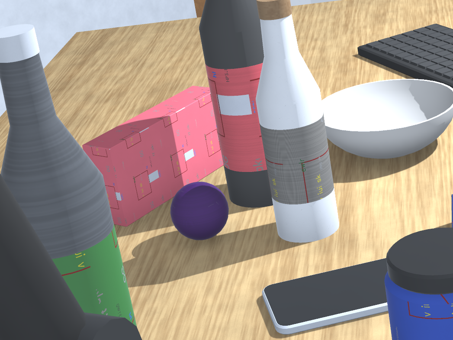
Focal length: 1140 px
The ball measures 5.5 cm across.
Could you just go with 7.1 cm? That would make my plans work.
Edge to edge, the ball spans 5.5 cm.
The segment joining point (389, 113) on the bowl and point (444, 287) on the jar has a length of 55 cm.
